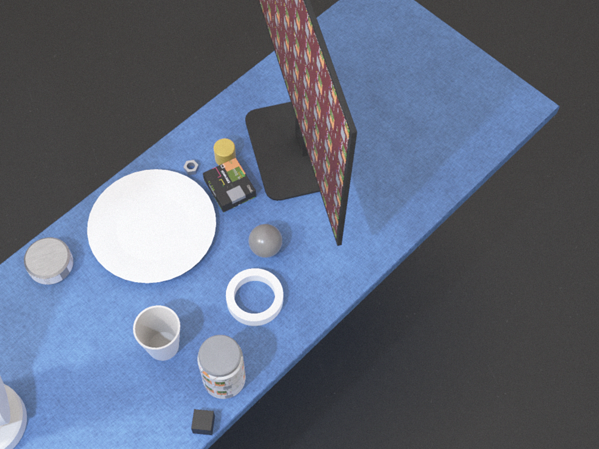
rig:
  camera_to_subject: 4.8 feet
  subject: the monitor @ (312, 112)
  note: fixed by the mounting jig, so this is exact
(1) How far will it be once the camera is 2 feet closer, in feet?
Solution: 2.8 feet
